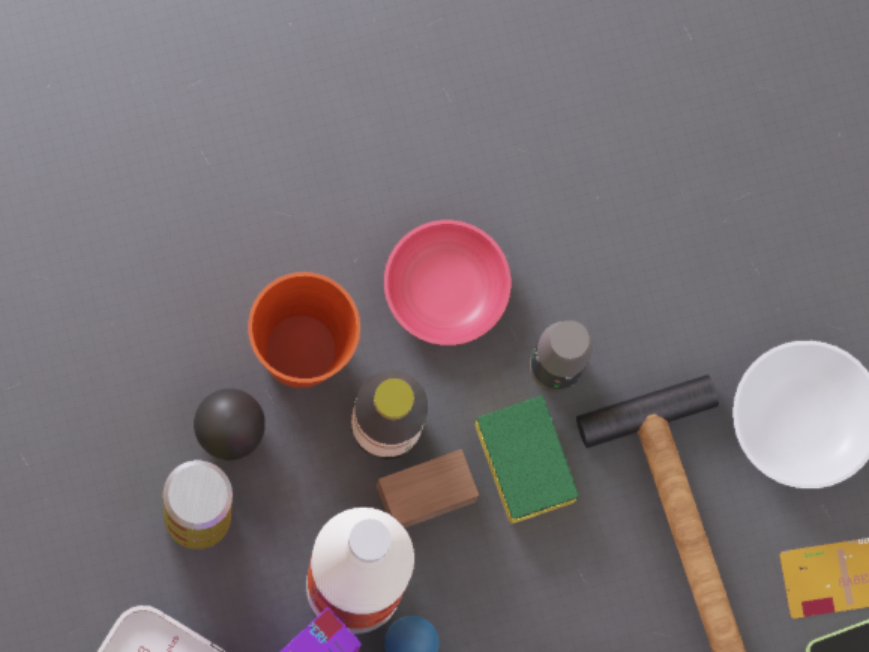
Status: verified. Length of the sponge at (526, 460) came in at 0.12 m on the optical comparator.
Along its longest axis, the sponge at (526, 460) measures 0.12 m.
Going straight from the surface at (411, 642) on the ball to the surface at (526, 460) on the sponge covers 0.24 m.
